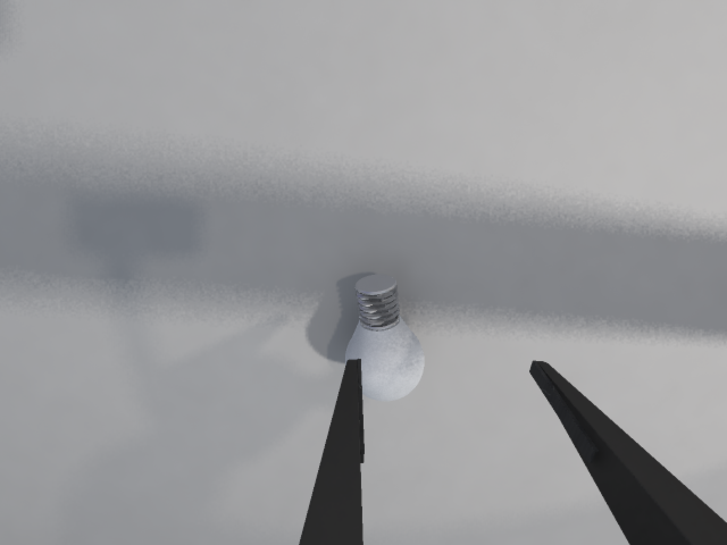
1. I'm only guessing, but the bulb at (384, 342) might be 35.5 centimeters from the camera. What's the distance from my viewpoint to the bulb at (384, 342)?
Roughly 21.3 centimeters
